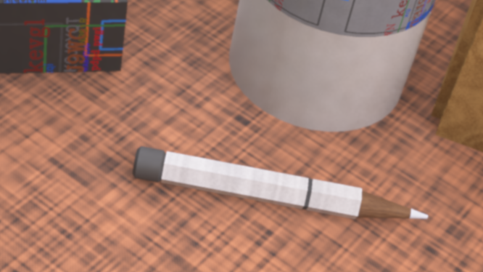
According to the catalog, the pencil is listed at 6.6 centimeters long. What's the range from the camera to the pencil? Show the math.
Real size ≈ 6.6 cm (from the question)
Edge pixels: (134, 161), (427, 217)
Size in pixels = √((427 − 134)² + (217 − 161)²) = 298 px
Focal length ≈ 1080 px
Distance from the camera = focal length × real size / size in pixels = 1080 × 6.6 / 298 = 23.9 cm
